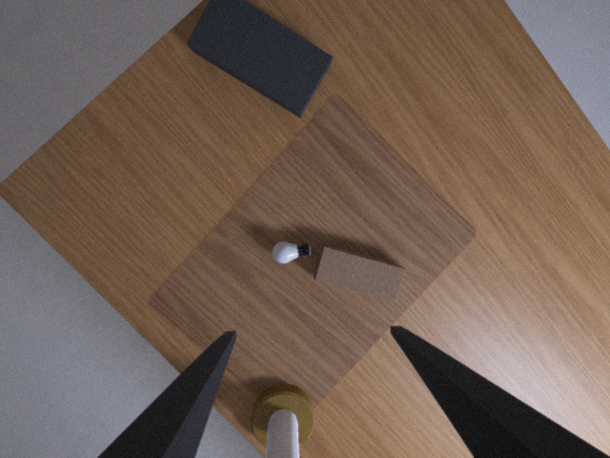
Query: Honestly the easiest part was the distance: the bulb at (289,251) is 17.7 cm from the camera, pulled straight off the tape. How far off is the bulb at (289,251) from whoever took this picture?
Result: 17.7 cm.
